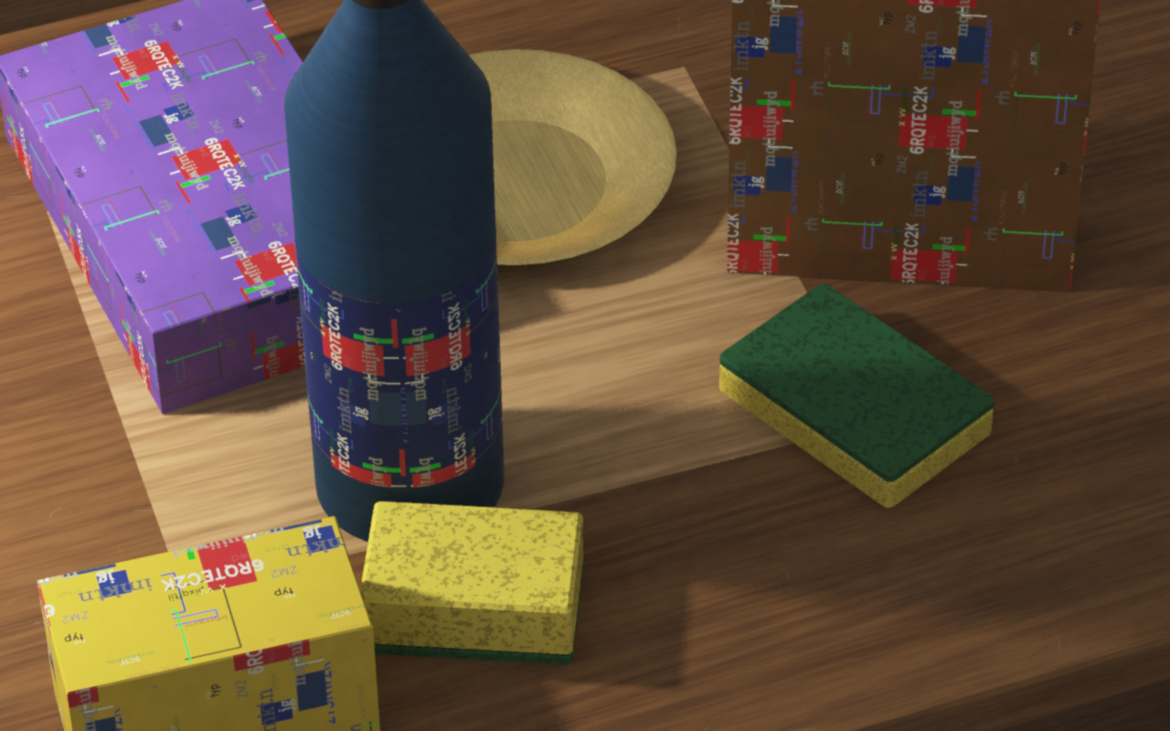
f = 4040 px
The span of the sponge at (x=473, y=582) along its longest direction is 0.1 m.
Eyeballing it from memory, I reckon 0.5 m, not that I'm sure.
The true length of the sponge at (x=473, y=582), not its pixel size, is 0.1 m.
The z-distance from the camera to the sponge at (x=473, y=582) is 1.8 m.
